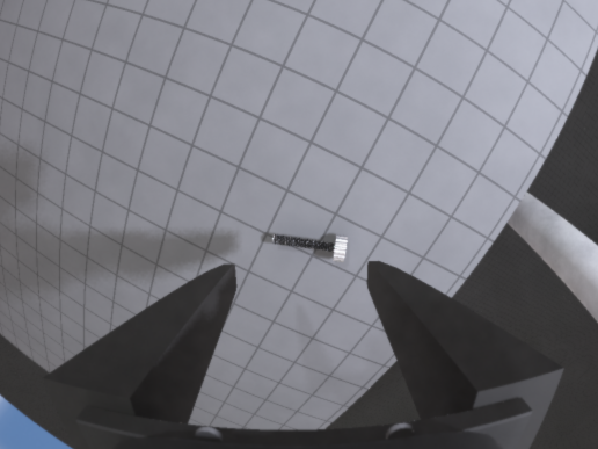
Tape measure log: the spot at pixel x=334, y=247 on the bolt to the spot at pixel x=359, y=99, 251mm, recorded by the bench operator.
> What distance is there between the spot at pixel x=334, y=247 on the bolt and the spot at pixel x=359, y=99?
251mm
